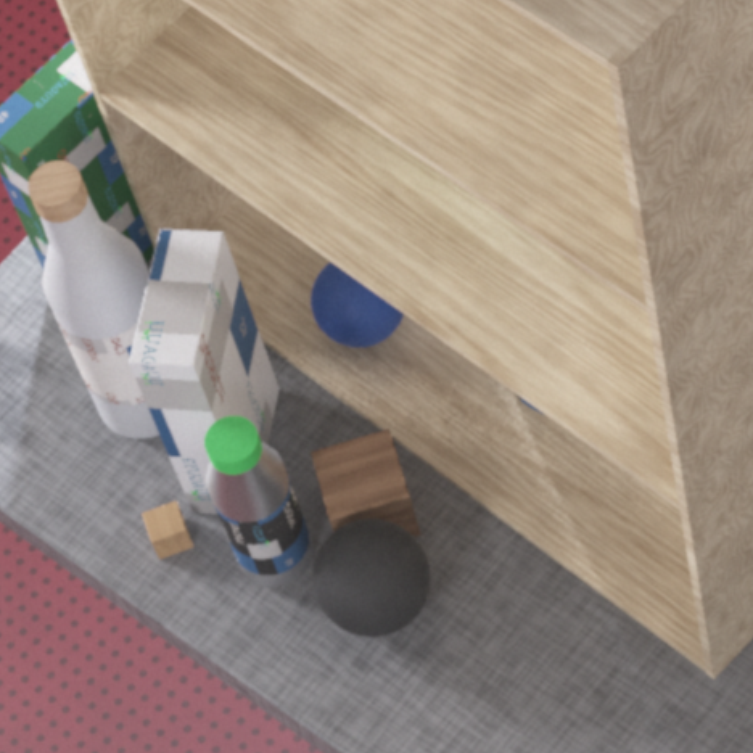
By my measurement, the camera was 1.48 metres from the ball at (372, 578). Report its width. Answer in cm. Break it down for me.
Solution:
Depth = 148.0 cm (given)
Edge pixels: (330, 536), (413, 620)
Span in the image = sqrt((413 - 330)^2 + (620 - 536)^2) = 118 px
Focal length: about 3110 px
Actual span = depth * span in the image / focal length = 148.0 * 118 / 3110 = 5.6 cm
